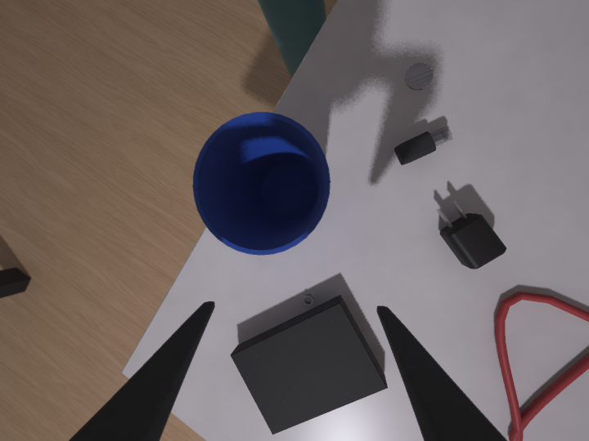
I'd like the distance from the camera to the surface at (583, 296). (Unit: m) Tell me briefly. It's 0.228 m away.
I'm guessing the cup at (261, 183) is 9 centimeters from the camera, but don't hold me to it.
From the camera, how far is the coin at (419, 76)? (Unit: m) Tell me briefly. About 0.238 m from the camera.
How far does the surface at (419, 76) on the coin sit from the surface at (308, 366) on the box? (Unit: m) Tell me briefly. Looks like 0.269 m.
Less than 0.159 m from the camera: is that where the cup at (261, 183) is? No
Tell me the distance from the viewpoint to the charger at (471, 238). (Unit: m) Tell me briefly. The depth is 0.216 m.
